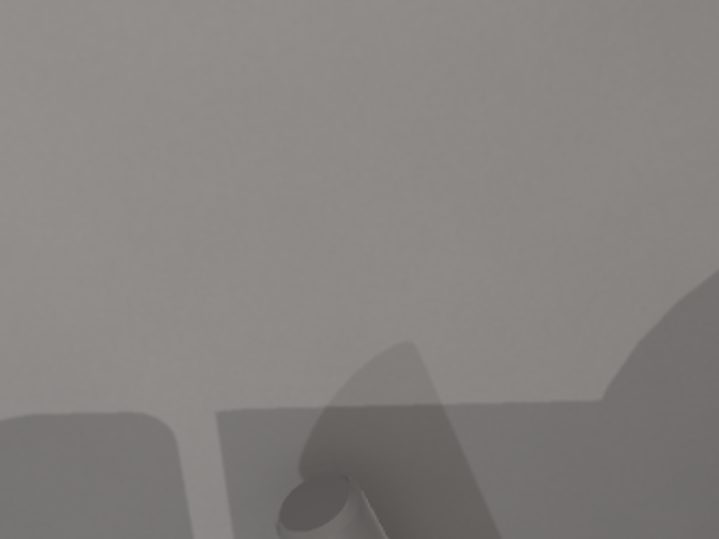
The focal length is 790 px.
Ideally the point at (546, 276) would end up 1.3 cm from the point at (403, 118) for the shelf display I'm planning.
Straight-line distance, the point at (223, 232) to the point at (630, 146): 4.1 cm.
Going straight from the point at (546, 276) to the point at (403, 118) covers 2.3 cm.
